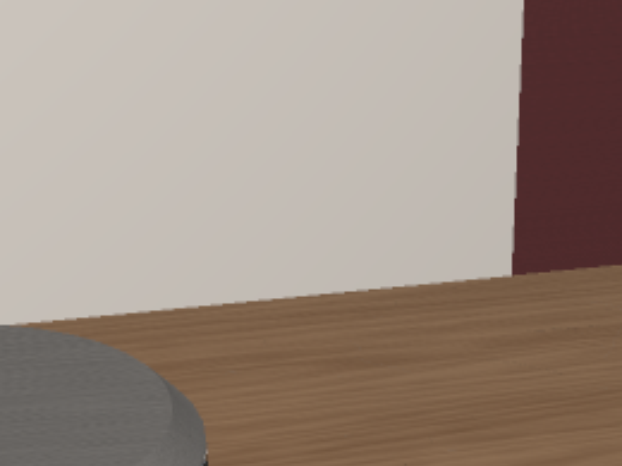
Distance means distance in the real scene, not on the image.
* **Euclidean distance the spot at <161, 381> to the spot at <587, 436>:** 11.1 in
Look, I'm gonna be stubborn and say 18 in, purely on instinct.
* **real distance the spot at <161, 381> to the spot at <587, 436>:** 11.1 in
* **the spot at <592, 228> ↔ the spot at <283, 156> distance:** 70.9 in
